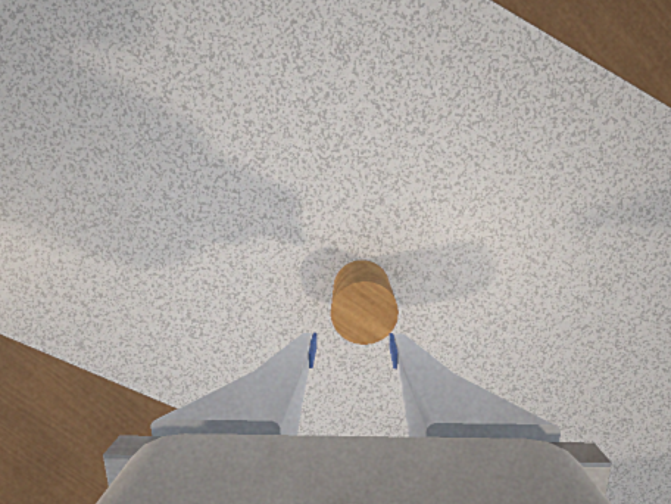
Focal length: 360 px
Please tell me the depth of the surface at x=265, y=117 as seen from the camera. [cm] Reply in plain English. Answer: The depth of the surface at x=265, y=117 is 19.6 cm.
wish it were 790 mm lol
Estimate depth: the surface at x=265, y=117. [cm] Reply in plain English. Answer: The z-distance from the camera to the surface at x=265, y=117 is 19.6 cm.
